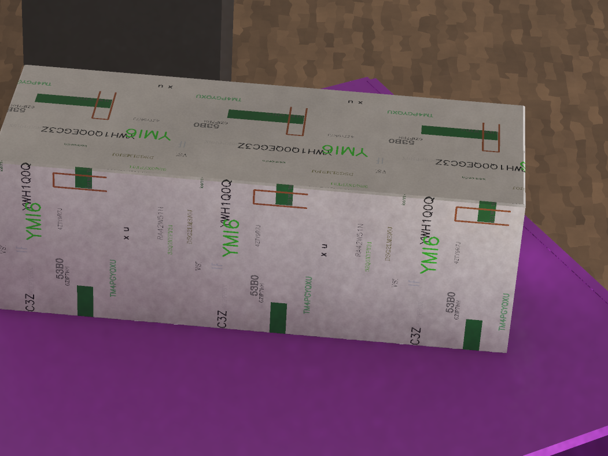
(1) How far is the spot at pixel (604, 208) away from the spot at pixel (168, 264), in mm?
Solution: Estimated: 2005 millimeters.
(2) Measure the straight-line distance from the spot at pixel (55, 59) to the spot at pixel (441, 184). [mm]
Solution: Around 1763 millimeters, point to point.
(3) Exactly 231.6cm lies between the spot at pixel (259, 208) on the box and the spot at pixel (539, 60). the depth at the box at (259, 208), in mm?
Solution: That's 842 millimeters.
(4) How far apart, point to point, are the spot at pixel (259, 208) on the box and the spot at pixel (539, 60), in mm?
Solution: No need to estimate: it's 2316 millimeters.
